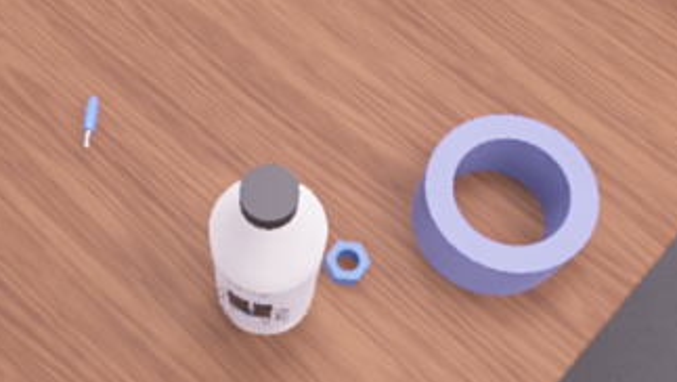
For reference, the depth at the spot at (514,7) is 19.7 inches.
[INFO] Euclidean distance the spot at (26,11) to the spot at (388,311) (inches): 11.2
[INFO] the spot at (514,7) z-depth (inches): 19.7
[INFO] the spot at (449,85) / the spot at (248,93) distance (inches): 4.7
